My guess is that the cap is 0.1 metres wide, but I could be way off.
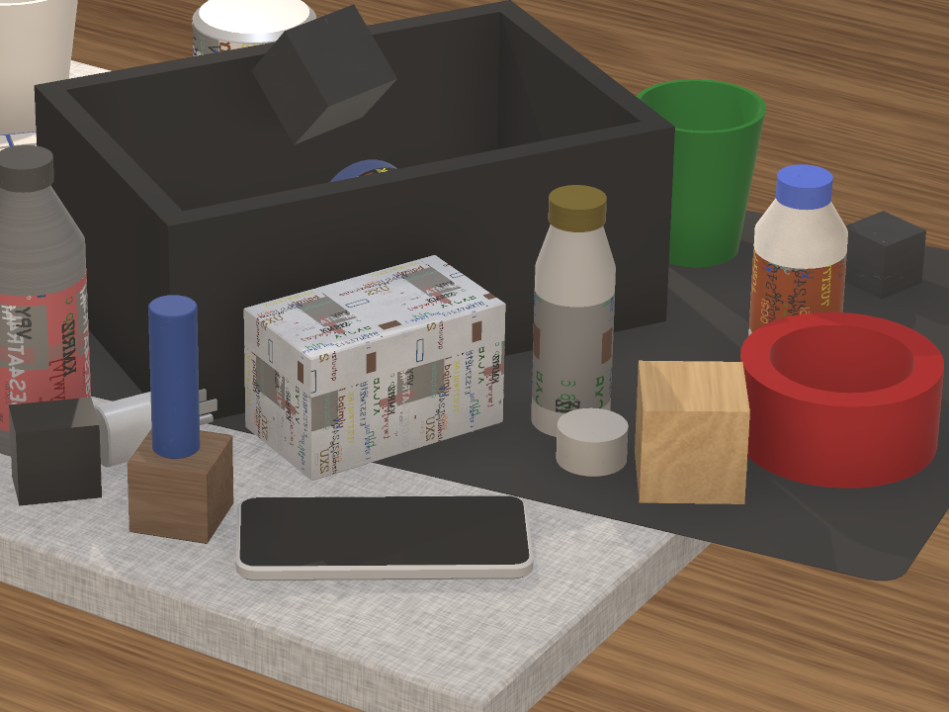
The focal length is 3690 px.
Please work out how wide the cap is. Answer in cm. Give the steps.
Distance from the camera ≈ 192.0 cm
Opposite edges: (557, 442), (627, 442)
Size in pixels = 627 - 557 = 70 px
True size = distance from the camera · size in pixels / focal length = 192.0 · 70 / 3690 = 3.6 cm
